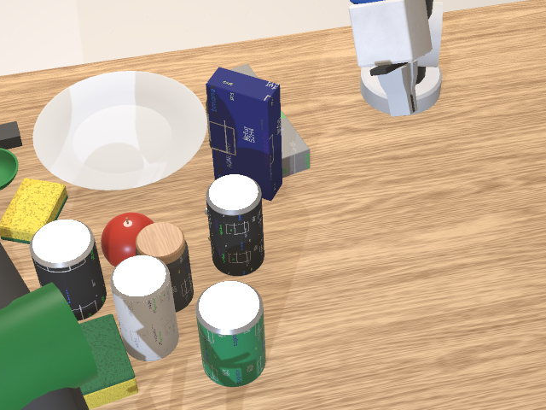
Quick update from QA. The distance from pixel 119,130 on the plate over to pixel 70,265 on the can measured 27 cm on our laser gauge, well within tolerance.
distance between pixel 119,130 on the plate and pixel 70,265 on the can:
27 cm.
